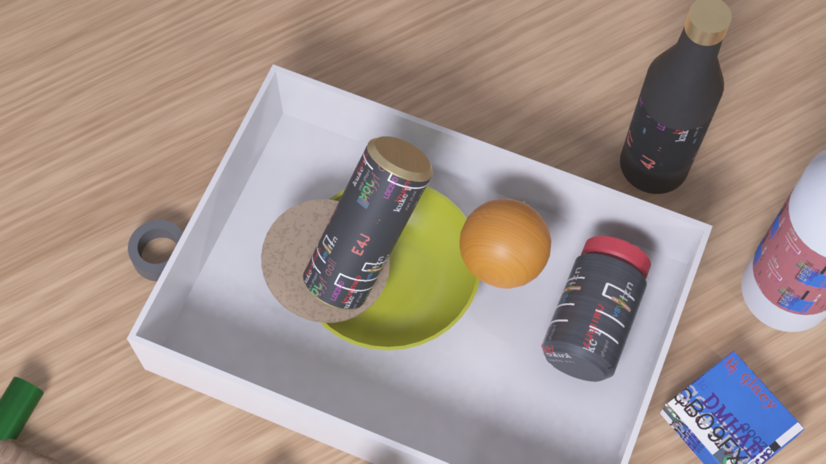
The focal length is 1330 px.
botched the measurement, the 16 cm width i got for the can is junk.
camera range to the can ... 97.7 cm
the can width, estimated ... 5.1 cm
